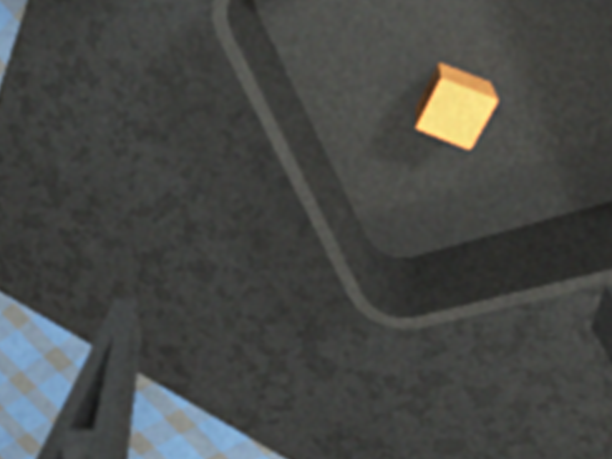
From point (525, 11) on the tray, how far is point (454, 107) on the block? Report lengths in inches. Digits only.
1.8
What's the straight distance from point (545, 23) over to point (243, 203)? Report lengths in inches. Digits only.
6.1
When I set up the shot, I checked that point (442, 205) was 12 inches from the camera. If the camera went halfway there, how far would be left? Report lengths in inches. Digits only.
6
